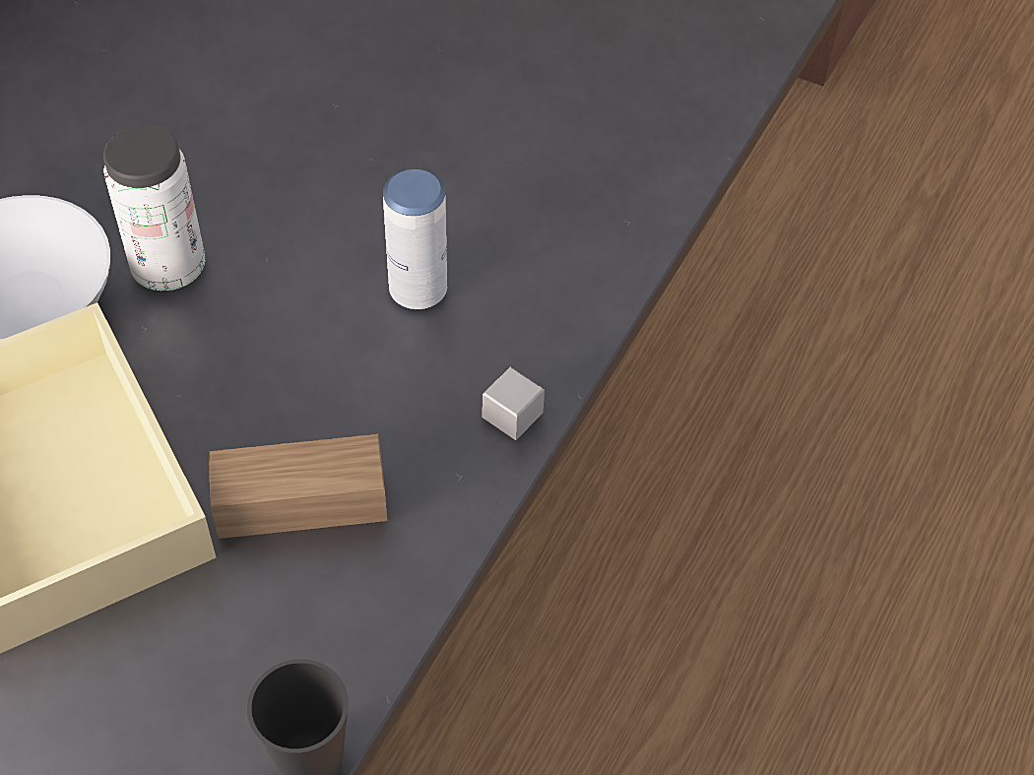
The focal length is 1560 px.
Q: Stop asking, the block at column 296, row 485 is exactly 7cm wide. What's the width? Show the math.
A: True size ≈ 7.0 cm (from the question)
So the width is 7.0 cm.
